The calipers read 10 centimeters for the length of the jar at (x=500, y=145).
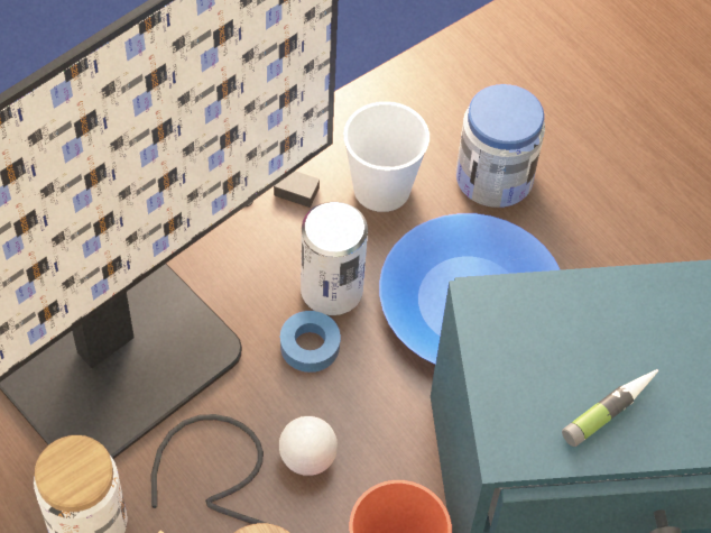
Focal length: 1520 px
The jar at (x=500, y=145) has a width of 6 centimeters.
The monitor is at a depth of 98 centimeters.
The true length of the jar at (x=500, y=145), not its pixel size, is 10 centimeters.
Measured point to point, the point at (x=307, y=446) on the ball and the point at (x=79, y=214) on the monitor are 24 centimeters apart.
